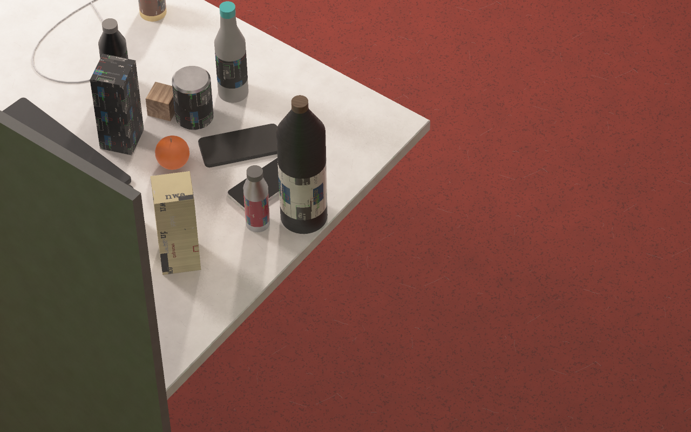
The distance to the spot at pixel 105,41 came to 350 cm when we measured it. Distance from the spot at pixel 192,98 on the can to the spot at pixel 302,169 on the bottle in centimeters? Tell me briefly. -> Straight line: 30 cm.
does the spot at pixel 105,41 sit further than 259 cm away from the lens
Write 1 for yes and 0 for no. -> 1
